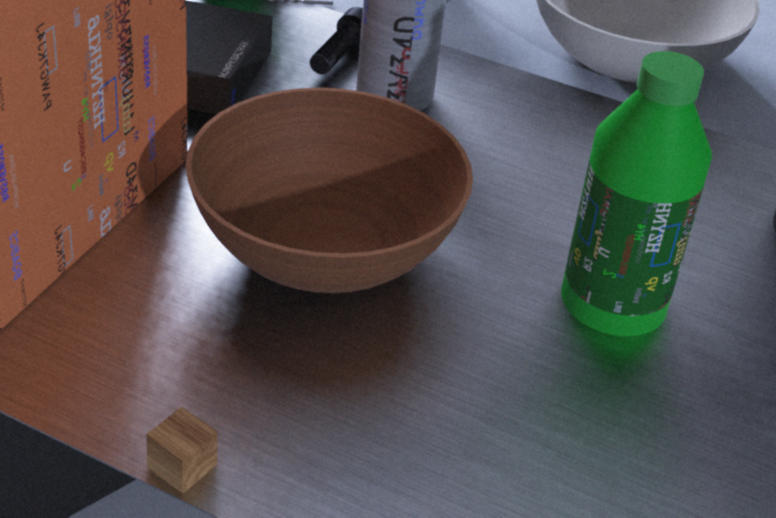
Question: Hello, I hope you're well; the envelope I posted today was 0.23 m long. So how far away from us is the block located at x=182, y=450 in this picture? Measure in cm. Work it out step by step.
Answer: True size ≈ 3.3 cm
Endpoints: (154, 472), (208, 426)
Apparent size = √((208 - 154)² + (472 - 426)²) = 71 px
Focal length ≈ 1240 px
Depth = focal length × true size / apparent size = 1240 × 3.3 / 71 = 57.6 cm
